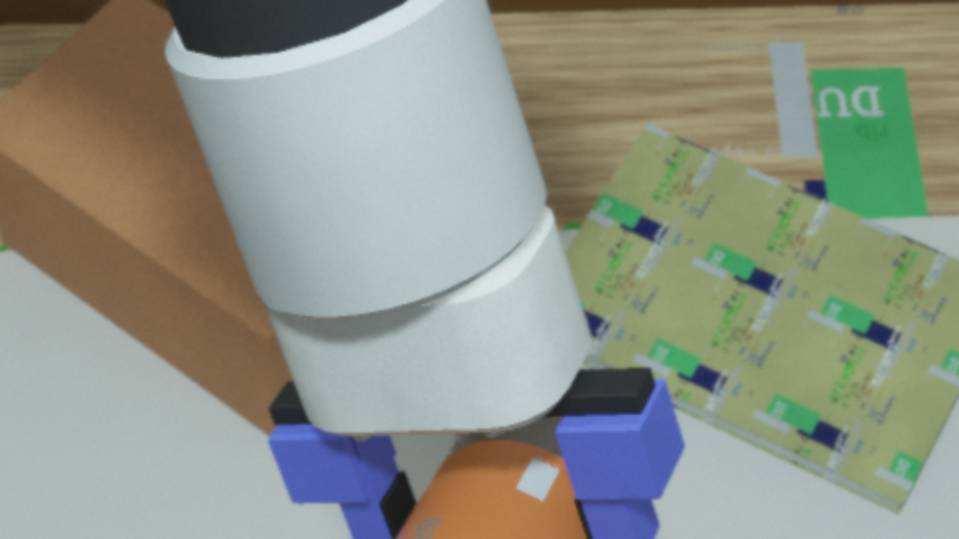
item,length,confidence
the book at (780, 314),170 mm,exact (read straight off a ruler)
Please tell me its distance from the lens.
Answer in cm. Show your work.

True size = 17.0 cm, as given
Opposite edges: (585, 222), (956, 399)
Size in pixels = √((956 − 585)² + (399 − 222)²) = 411 px
Focal length ≈ 2380 px
Distance = focal length × true size ÷ size in pixels = 2380 × 17.0 ÷ 411 = 98.4 cm
